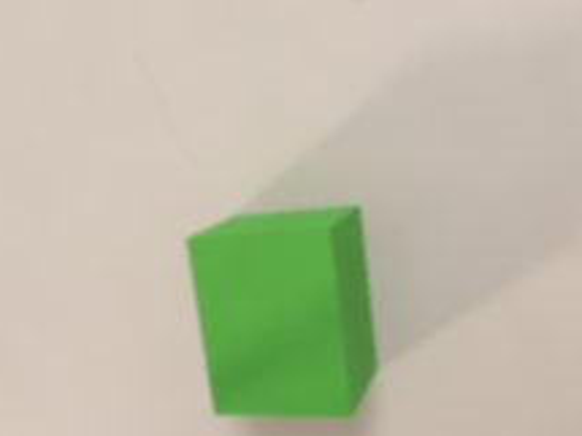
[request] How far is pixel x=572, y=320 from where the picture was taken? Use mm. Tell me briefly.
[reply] Around 142 mm.
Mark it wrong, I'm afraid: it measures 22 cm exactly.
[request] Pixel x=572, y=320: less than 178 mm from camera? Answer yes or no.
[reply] no
